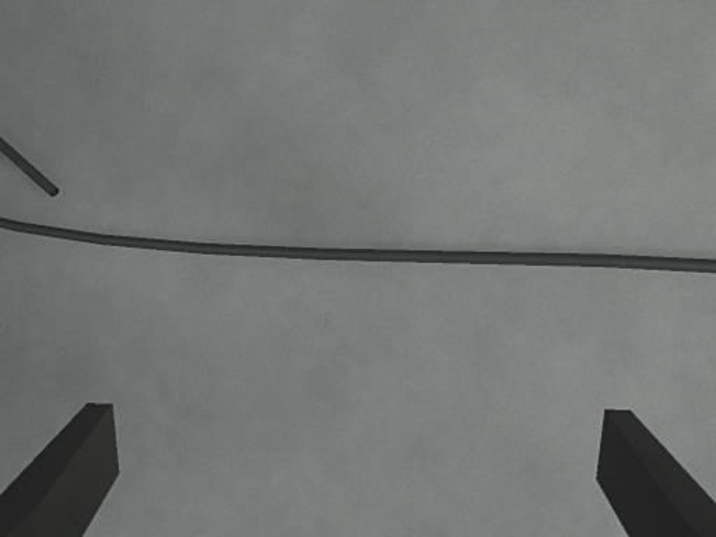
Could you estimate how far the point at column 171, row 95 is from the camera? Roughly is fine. 0.22 m
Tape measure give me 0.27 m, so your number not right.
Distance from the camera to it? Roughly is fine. 0.27 m
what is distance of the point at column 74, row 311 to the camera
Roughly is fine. 0.29 m
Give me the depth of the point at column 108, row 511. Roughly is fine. 0.29 m
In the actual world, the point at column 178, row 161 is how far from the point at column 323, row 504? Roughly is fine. 0.14 m
